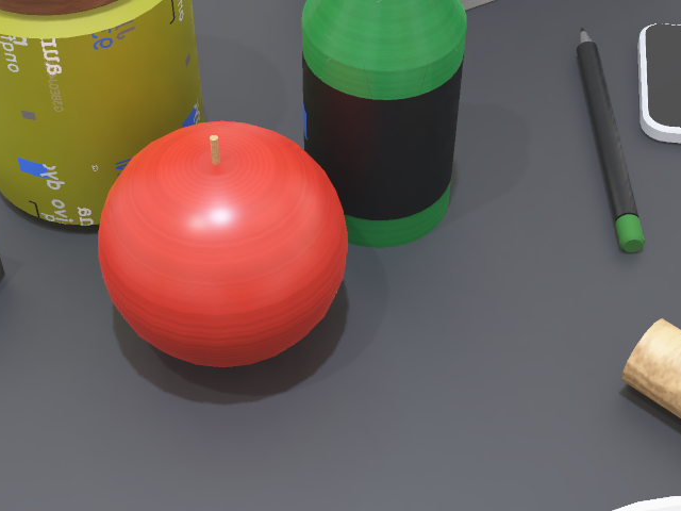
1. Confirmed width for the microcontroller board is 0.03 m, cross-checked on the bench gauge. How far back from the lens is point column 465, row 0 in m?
The depth is 0.555 m.
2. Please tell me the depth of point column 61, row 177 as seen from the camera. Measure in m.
0.447 m.
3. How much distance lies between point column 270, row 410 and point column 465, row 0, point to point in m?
Close to 0.228 m.
